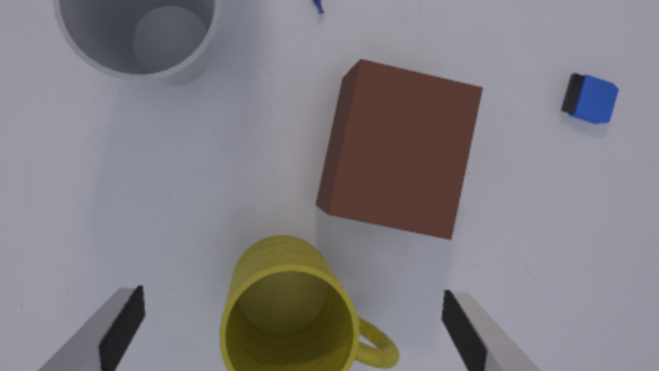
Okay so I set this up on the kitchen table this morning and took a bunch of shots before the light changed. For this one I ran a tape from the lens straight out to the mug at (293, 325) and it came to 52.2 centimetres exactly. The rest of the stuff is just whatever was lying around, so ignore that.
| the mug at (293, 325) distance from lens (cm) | 52.2 |
